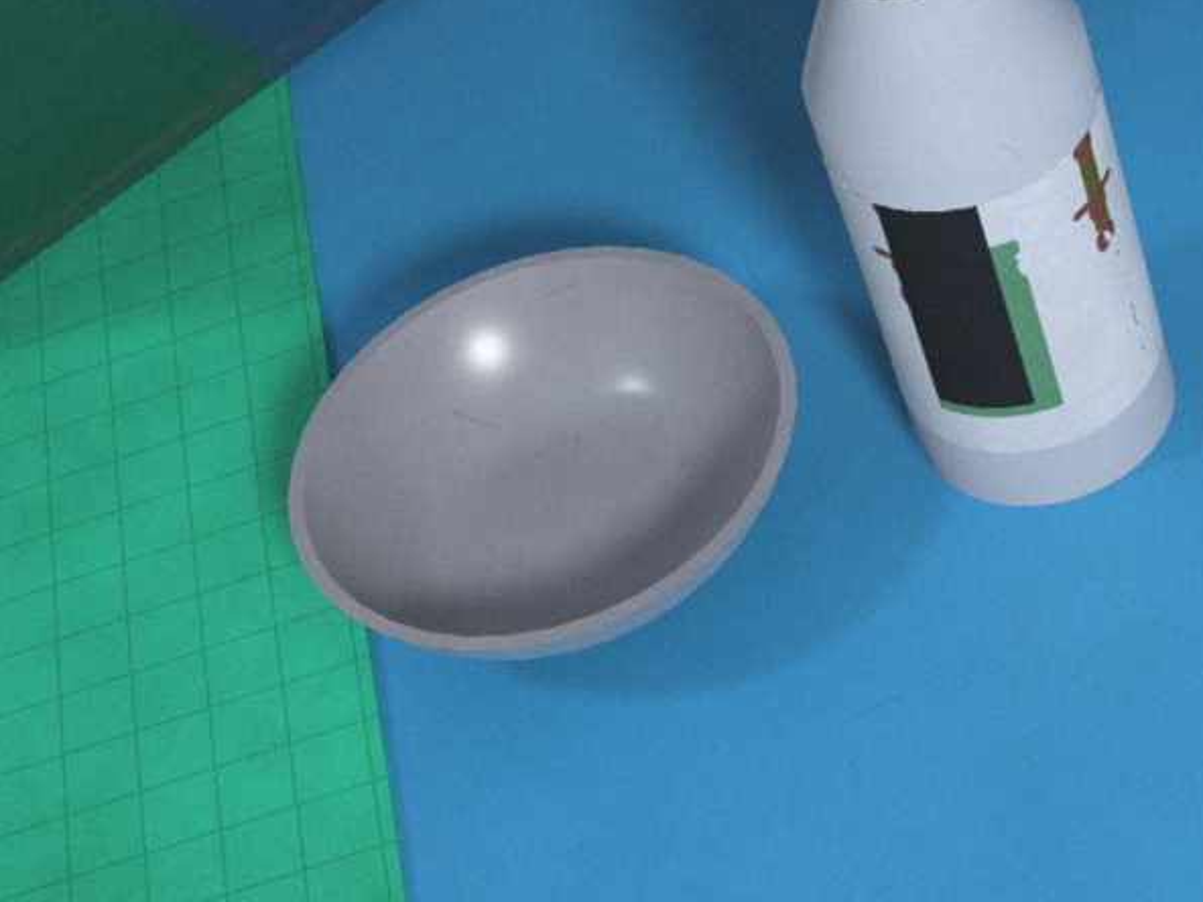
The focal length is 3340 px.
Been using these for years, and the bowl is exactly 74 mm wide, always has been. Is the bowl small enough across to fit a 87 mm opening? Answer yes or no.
Yes

